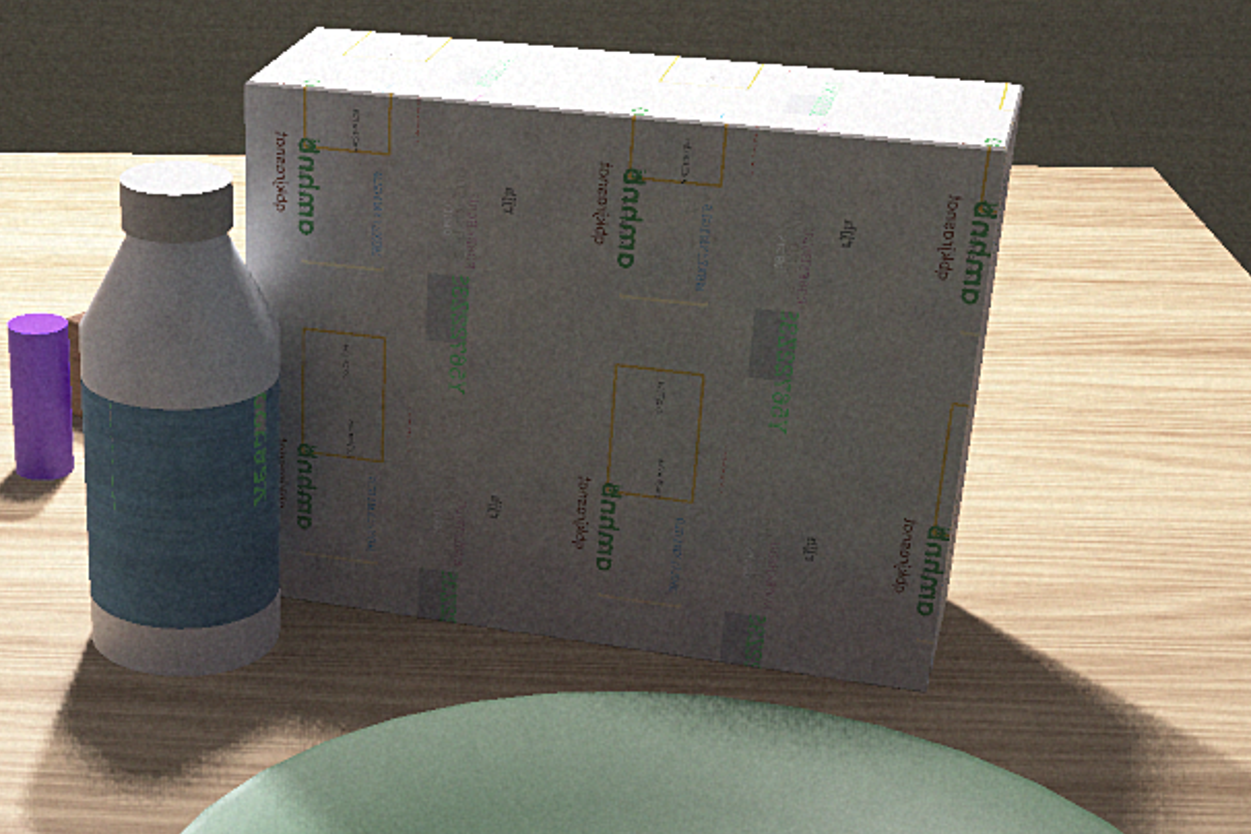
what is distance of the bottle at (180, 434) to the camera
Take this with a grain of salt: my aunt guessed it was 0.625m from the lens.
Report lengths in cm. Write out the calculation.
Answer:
Physical size ≈ 5.3 cm
Edge pixels: (83, 419), (277, 419)
Apparent size = 277 - 83 = 194 px
Focal length ≈ 2460 px
Distance = focal length × physical size / apparent size = 2460 × 5.3 / 194 = 67.2 cm
